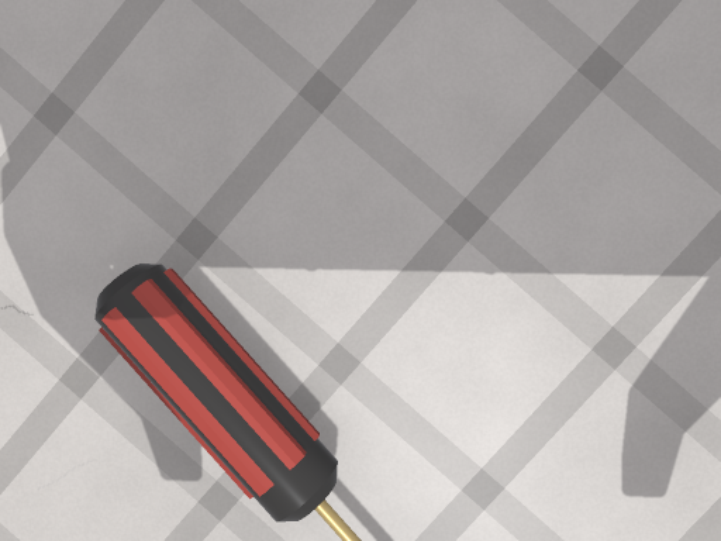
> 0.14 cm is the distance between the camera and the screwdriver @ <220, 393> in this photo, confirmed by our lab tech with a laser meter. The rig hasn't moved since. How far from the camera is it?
0.14 cm can't be right. It looks like about 0.138 metres.
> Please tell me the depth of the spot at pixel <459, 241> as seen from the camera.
approx. 0.151 metres
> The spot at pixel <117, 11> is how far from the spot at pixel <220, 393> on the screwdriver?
approx. 0.089 metres
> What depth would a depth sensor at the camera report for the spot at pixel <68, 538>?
approx. 0.161 metres
